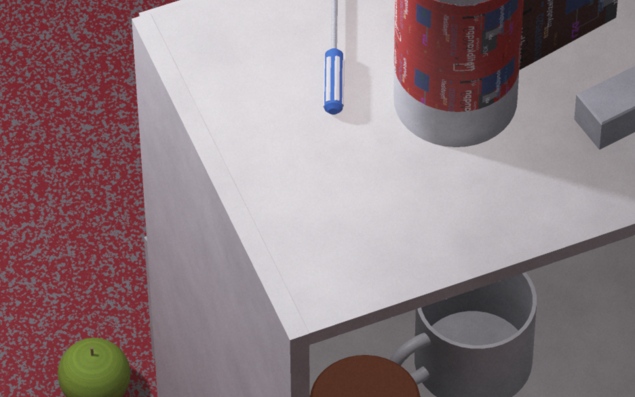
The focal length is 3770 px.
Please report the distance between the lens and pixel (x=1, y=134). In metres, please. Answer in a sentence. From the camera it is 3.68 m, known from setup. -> The depth is 3.68 m.
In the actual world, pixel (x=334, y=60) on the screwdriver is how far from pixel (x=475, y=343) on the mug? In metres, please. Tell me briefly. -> 0.35 m
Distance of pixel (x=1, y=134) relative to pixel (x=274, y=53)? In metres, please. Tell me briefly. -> 0.82 m
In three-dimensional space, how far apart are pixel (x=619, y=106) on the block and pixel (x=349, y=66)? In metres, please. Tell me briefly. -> 0.22 m
